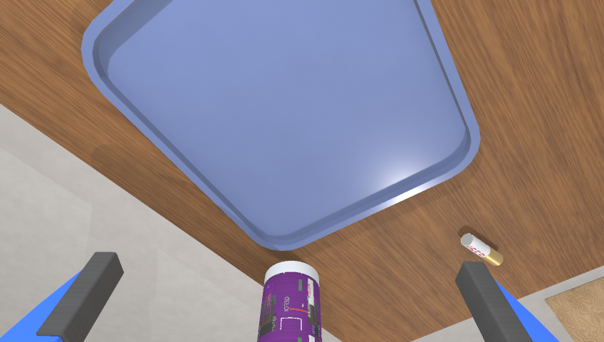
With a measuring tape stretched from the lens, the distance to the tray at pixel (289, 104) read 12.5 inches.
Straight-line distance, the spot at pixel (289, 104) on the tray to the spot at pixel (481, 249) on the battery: 12.3 inches.
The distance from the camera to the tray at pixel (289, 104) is 12.5 inches.
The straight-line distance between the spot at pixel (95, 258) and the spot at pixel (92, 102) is 10.4 inches.
